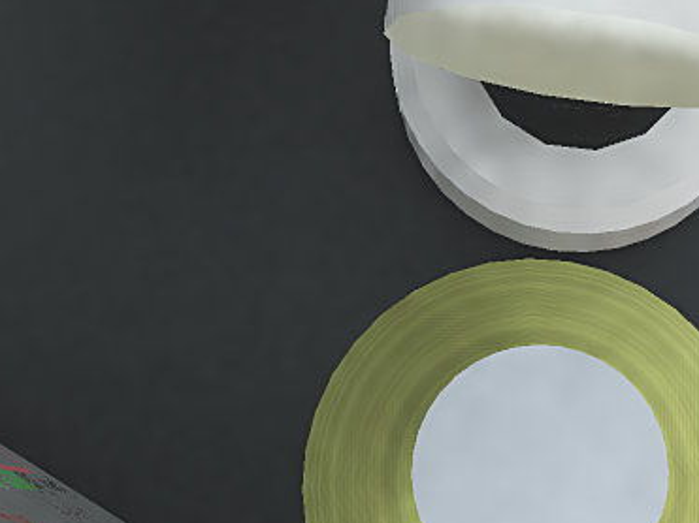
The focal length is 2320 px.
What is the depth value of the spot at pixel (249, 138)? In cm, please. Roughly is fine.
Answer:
47 cm
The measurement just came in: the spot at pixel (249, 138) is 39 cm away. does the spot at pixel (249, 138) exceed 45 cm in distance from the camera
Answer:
Nope
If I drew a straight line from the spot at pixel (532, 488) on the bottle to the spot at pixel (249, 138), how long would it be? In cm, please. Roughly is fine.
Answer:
18 cm
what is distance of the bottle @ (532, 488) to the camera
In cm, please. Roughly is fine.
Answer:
22 cm
